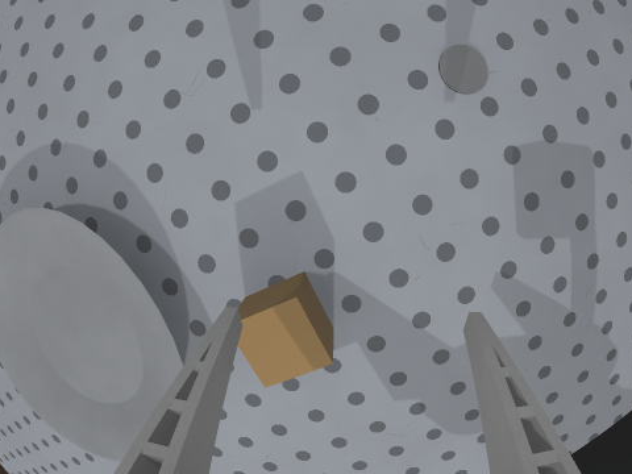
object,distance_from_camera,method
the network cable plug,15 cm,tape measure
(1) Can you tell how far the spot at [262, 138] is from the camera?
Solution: 14.7 cm.
